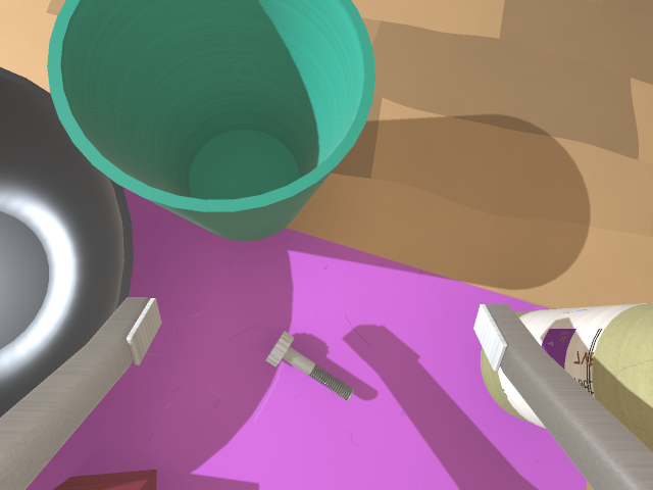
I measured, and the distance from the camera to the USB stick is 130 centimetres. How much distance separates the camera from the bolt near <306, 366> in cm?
About 16.5 centimetres.

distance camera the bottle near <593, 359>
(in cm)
It's roughly 12 centimetres from the lens.

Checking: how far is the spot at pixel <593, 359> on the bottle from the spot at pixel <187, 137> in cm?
I'd say 17 centimetres.

